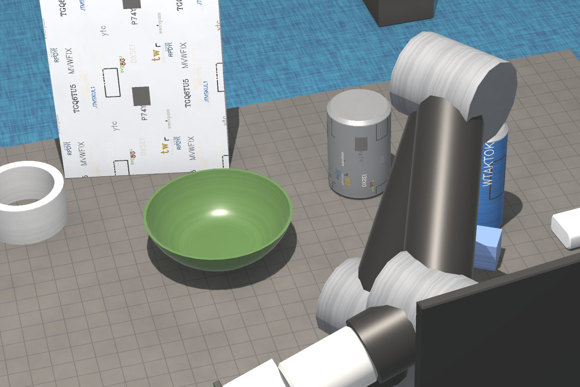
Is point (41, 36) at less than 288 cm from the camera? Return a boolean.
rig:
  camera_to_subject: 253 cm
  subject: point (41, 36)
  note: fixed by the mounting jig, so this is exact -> True.
